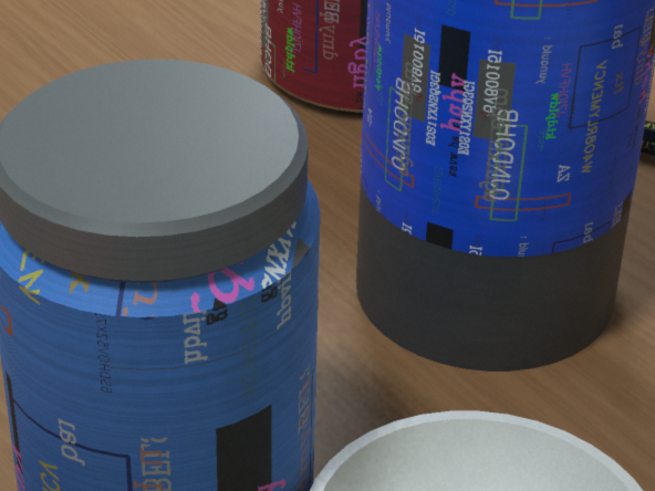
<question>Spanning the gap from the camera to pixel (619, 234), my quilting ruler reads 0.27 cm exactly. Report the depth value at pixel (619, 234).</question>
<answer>I think there's been a mix-up: it looks like 45.9 cm, not 0.27 cm.</answer>
